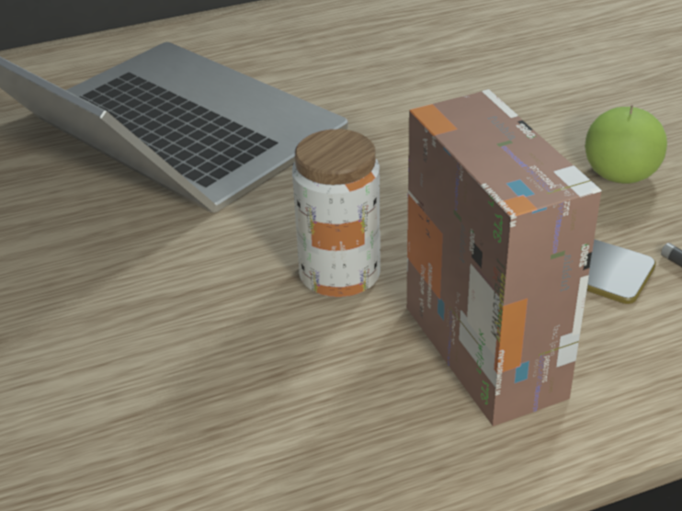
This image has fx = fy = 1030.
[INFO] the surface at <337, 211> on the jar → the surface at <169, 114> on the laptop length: 393 millimeters.
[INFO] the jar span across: 74 millimeters.
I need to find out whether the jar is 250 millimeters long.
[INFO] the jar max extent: 154 millimeters.
